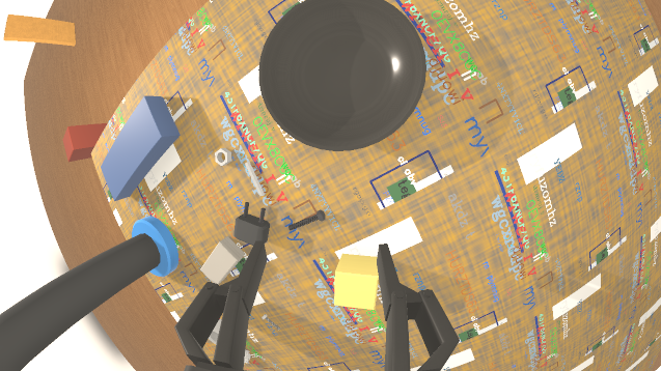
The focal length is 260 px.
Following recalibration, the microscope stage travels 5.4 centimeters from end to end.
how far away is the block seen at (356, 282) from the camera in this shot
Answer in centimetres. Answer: around 21.6 centimeters
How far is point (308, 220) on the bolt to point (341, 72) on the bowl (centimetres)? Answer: around 14.1 centimeters
